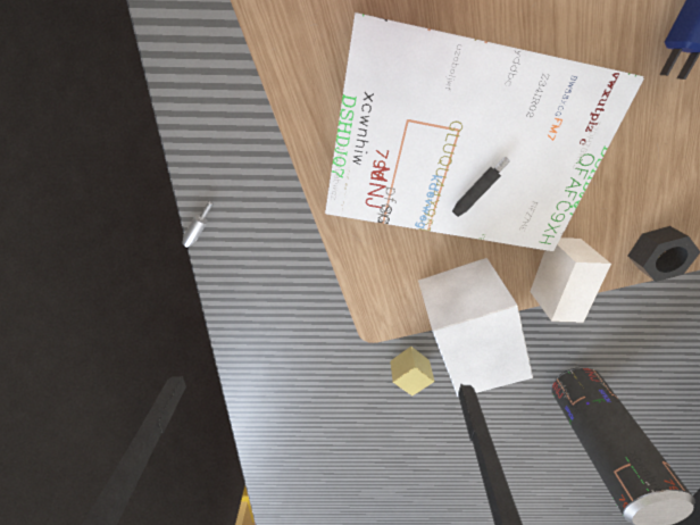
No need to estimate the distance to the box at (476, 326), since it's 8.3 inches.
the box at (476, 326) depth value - 8.3 inches.
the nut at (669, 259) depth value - 9.5 inches.
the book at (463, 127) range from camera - 7.7 inches.
